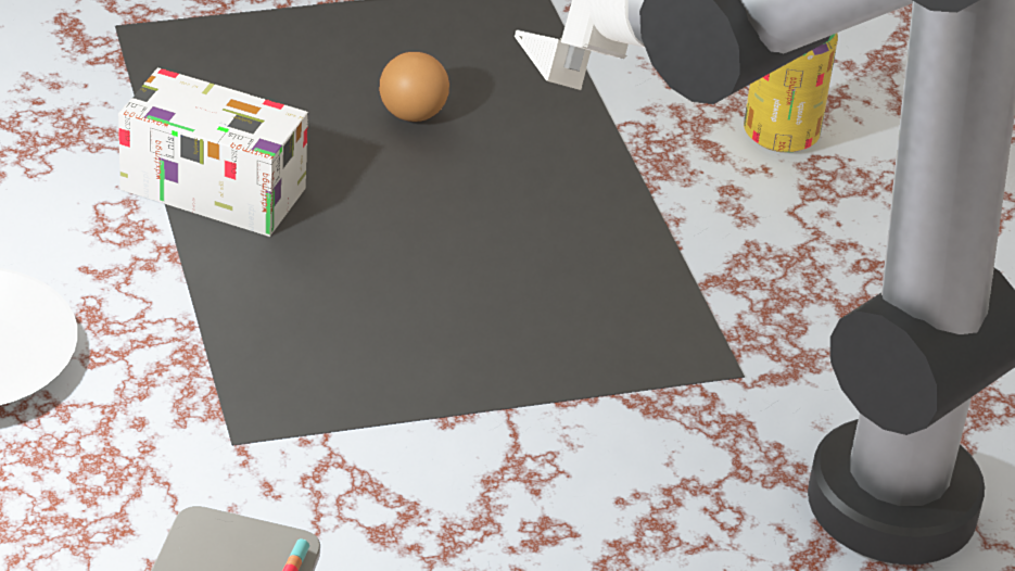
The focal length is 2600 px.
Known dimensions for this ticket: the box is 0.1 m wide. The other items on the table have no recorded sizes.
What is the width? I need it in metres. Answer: 0.1 m.
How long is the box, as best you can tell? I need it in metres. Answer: 0.15 m.
